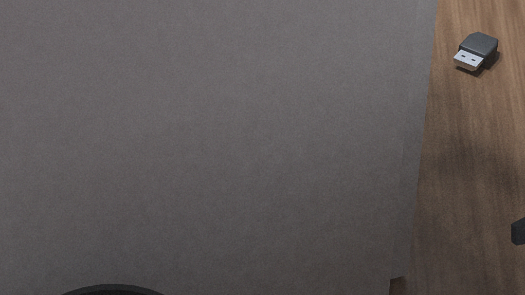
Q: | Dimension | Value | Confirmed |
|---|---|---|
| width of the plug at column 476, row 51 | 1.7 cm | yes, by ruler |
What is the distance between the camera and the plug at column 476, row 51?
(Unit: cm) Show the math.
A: Real size = 1.7 cm, as given
Edges: (459, 44), (493, 58)
Size in pixels = √((493 - 459)² + (58 - 44)²) = 37 px
Focal length ≈ 1440 px
Distance from the camera = focal length × real size / size in pixels = 1440 × 1.7 / 37 = 66.2 cm
